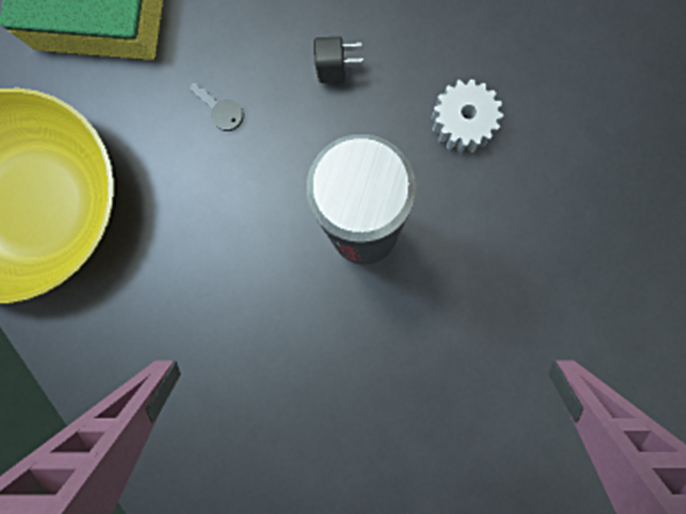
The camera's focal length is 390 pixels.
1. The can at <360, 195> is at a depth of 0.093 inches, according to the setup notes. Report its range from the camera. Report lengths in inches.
I think there's been a mix-up: it looks like 7.2 inches, not 0.093 inches.
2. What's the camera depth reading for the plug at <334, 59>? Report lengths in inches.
12 inches
